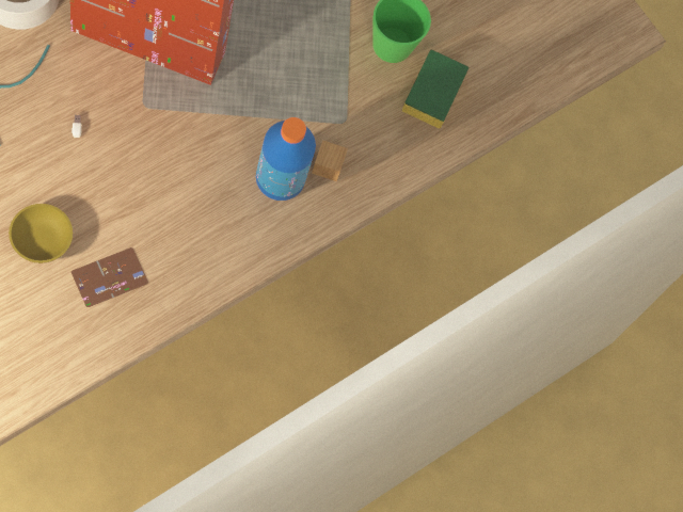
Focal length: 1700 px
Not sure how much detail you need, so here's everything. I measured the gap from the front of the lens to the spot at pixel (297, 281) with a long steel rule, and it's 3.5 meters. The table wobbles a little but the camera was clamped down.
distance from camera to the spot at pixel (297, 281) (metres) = 3.5
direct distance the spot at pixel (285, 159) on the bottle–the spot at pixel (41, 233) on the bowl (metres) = 0.38
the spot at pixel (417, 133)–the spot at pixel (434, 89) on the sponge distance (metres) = 0.07
